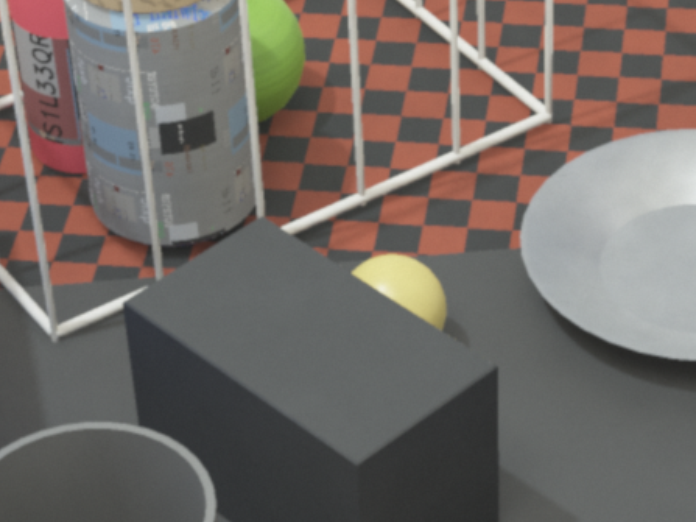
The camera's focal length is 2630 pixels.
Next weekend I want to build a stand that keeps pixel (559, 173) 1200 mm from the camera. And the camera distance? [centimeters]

110.8

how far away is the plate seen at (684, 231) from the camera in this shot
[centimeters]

109.8

